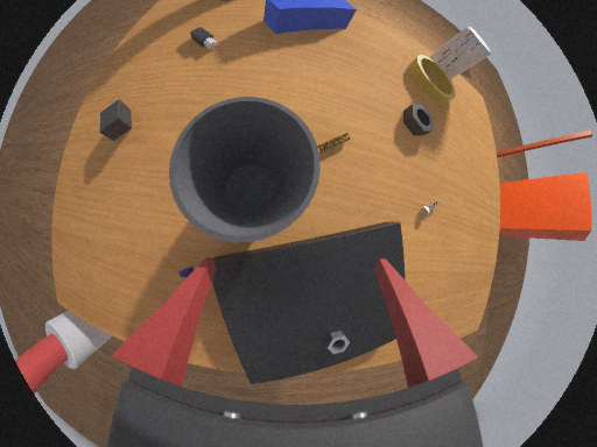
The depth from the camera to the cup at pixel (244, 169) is 17 centimetres.
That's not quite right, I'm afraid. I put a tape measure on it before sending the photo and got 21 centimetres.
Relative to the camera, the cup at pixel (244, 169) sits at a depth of 21 centimetres.
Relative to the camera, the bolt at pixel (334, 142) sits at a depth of 22 centimetres.
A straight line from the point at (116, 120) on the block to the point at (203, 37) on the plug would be 18 centimetres long.
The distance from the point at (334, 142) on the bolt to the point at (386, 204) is 11 centimetres.
